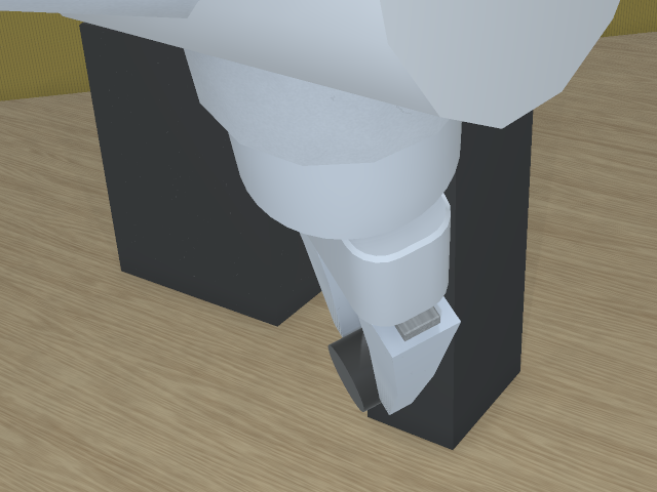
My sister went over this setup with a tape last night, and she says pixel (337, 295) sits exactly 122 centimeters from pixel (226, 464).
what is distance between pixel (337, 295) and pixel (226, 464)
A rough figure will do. I'll go with the given 122 centimeters.
